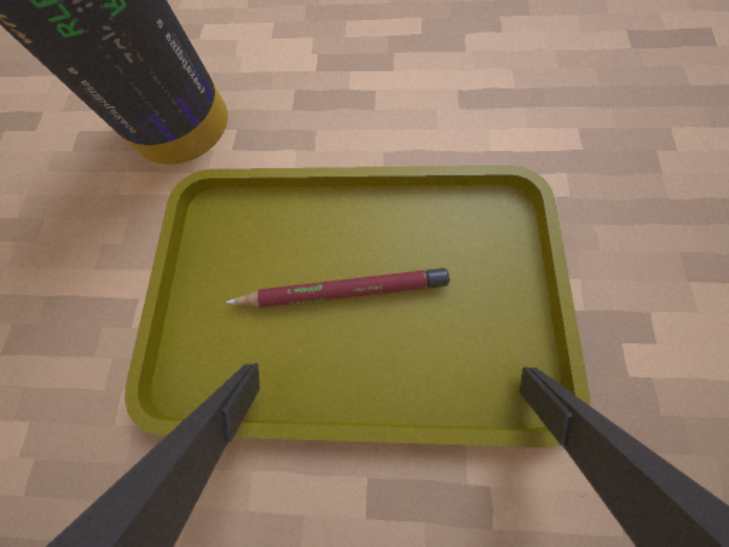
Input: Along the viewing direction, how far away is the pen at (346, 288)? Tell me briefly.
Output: The camera depth at the pen at (346, 288) is 5.3 inches.
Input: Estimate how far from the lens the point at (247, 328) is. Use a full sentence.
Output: The range from the camera to the point at (247, 328) is 5.5 inches.
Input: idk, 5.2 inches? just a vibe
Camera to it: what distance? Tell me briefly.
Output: The depth of the point at (247, 328) is 5.5 inches.
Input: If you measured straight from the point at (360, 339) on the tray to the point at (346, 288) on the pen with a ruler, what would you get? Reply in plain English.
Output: Straight-line distance, the point at (360, 339) on the tray to the point at (346, 288) on the pen: 0.9 inches.
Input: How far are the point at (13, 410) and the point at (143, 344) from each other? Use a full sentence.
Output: In the real scene, the point at (13, 410) and the point at (143, 344) are separated by 2.5 inches, point to point.
